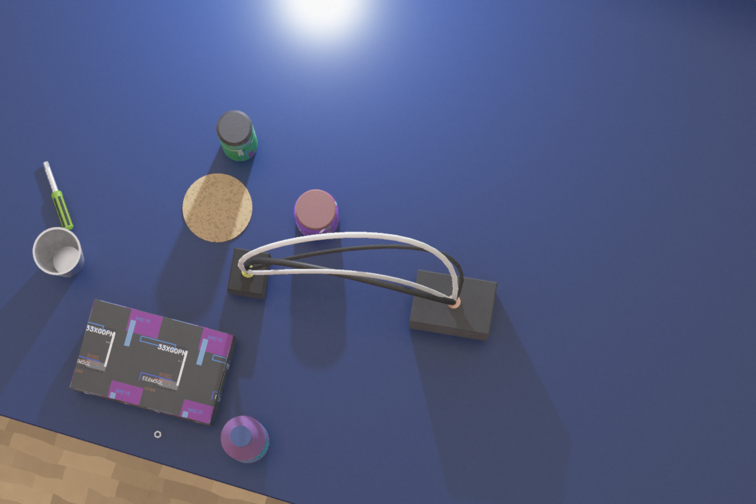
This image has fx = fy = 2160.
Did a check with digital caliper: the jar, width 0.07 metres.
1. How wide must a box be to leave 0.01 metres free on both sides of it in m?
0.09 metres.
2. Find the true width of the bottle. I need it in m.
0.08 metres.
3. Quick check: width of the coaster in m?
0.11 metres.
